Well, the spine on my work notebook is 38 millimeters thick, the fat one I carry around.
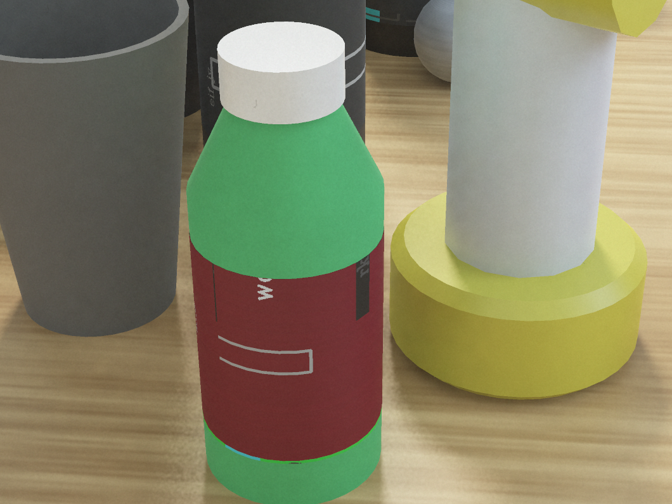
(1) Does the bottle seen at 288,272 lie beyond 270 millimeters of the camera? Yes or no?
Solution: yes
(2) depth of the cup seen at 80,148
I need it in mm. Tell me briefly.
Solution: I'd say 387 millimeters.
